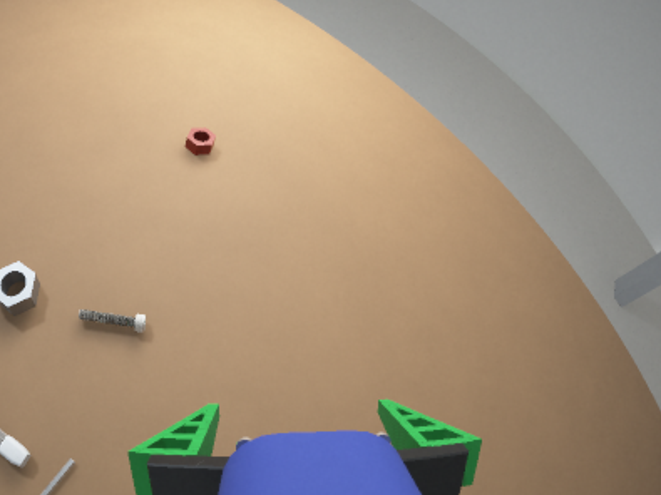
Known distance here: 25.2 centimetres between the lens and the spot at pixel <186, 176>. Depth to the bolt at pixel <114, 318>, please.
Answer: roughly 17.6 centimetres
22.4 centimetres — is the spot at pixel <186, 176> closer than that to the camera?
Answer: no
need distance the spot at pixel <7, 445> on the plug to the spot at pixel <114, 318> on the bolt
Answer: roughly 8.4 centimetres
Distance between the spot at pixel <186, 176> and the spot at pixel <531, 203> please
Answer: roughly 177 centimetres
